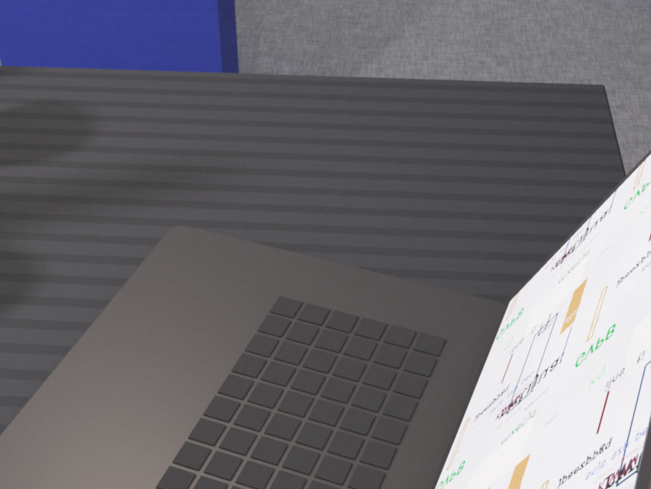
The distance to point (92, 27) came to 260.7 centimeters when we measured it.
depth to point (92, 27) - 260.7 centimeters
